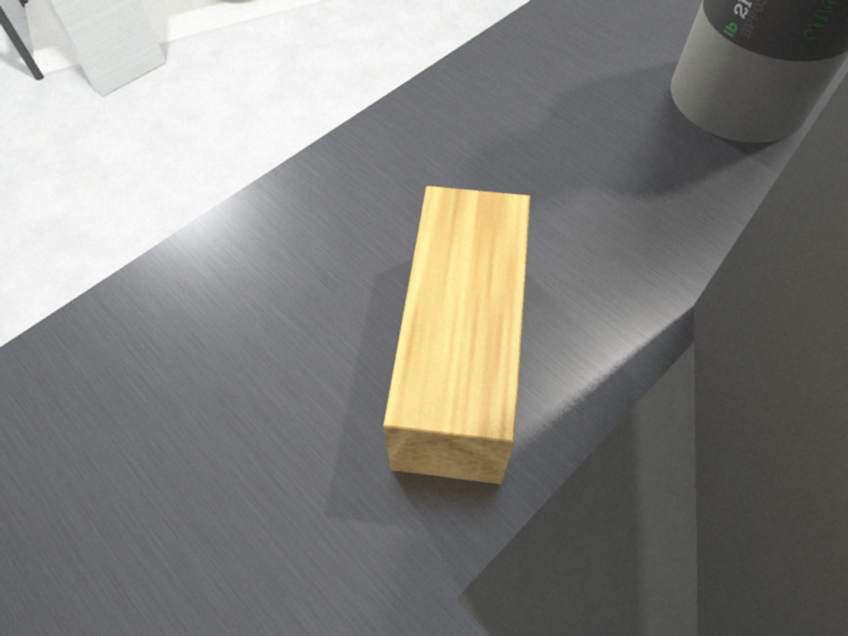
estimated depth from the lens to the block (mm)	179
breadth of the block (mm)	34
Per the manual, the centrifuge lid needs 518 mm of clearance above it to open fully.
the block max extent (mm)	91
